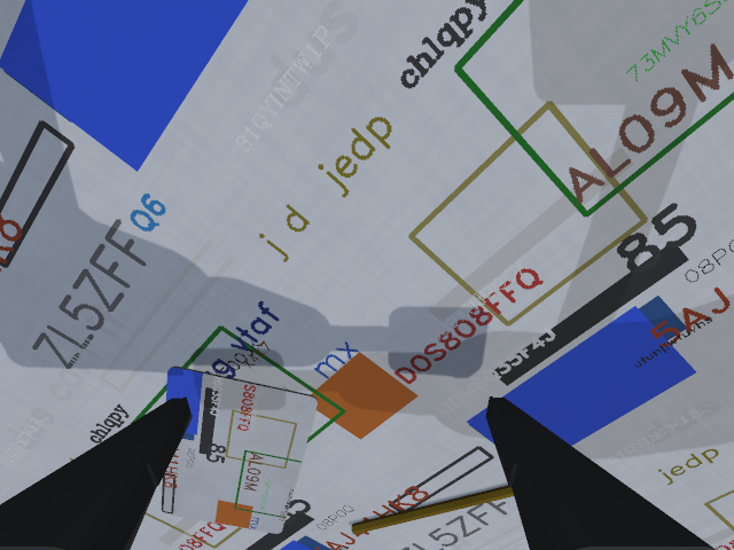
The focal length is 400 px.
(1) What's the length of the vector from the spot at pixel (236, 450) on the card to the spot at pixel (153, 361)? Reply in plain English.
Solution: Looks like 4.9 cm.
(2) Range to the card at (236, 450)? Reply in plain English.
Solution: The depth is 15.9 cm.
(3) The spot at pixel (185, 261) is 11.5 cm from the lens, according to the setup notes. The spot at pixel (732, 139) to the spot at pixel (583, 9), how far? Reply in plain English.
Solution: It comes to 4.9 cm.
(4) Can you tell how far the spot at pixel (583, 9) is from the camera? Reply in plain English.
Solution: It's 8.6 cm away.
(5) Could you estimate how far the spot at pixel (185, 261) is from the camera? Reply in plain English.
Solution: It's 11.5 cm, as stated.
